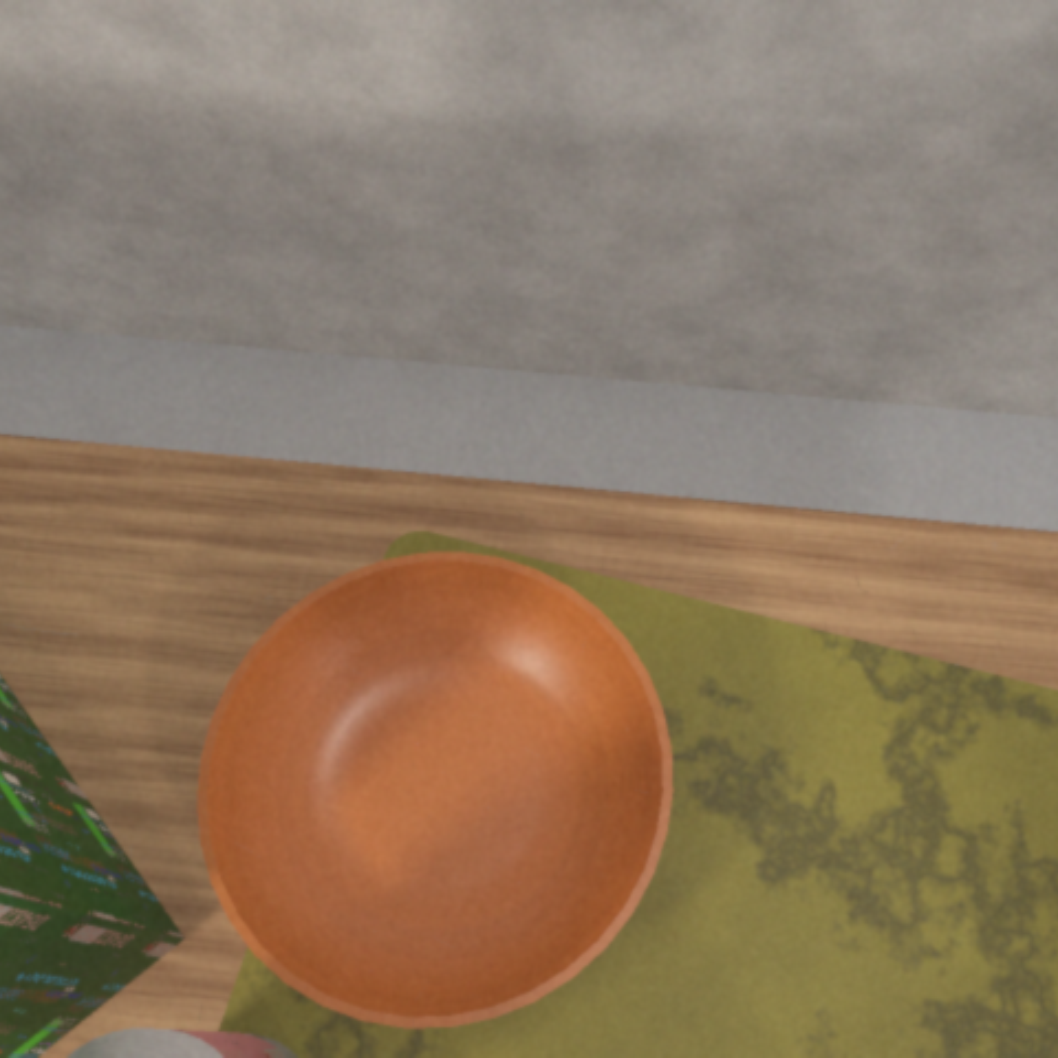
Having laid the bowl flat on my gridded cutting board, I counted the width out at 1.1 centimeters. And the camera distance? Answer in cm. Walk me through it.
1.1 centimeters can't be right, so I'll go by the picture.
Real span ≈ 14.4 cm
Edges: (199, 789), (671, 789)
Span in the image = 671 - 199 = 472 px
Focal length ≈ 1390 px
Distance = focal length × real span / span in the image = 1390 × 14.4 / 472 = 42.4 cm
